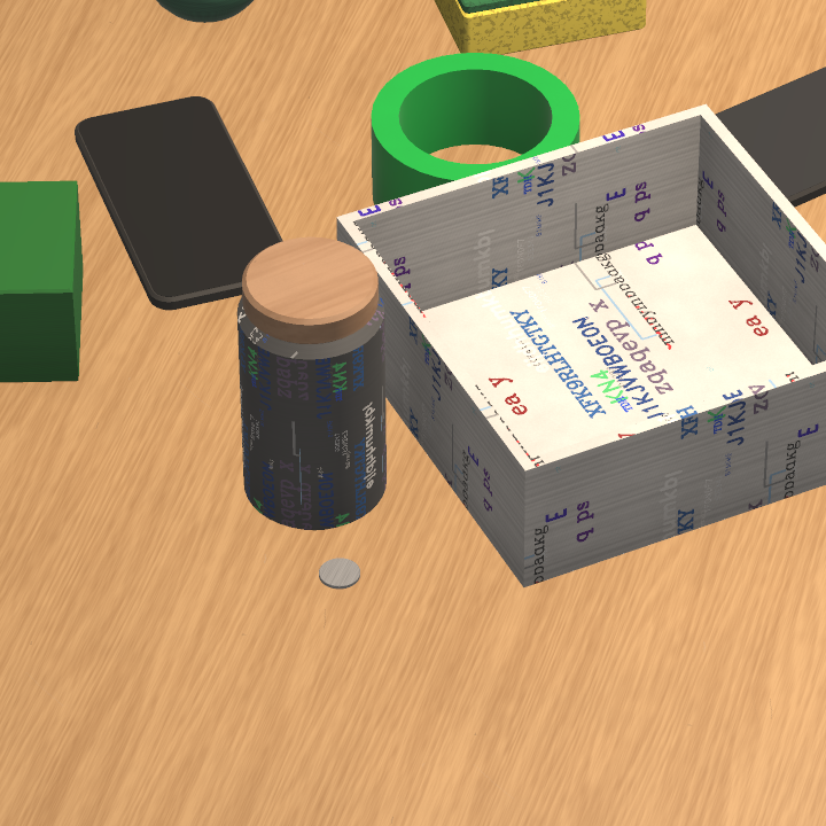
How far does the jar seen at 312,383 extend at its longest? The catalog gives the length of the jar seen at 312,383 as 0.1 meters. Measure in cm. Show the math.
Actual size ≈ 10.0 cm (your figure)
So the length is 10.0 cm.
